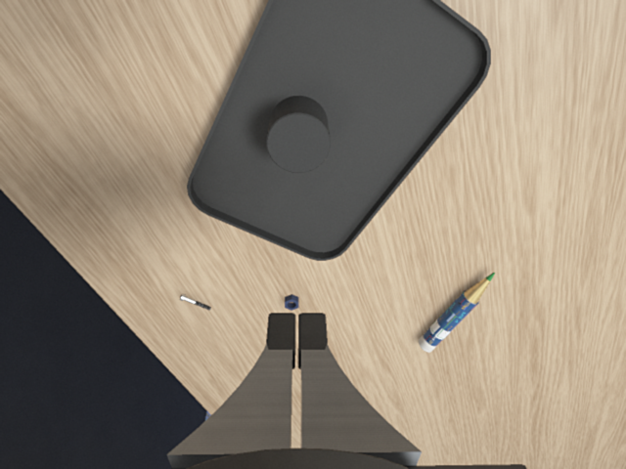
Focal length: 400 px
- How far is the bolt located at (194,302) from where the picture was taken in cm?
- 35.4 cm
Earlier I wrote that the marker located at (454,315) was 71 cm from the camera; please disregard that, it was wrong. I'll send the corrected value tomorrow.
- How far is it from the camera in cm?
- 35.7 cm
